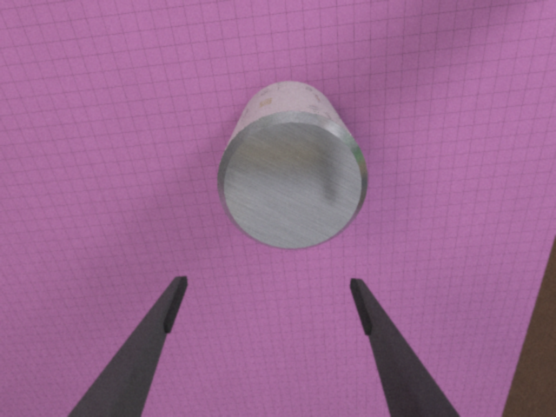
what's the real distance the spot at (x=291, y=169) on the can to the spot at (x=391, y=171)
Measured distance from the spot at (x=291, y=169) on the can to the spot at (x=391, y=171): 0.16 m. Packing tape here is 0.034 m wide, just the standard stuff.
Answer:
0.16 m
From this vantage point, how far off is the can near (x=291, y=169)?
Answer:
0.179 m
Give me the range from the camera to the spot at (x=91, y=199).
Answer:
0.324 m
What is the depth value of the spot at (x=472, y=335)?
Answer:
0.399 m
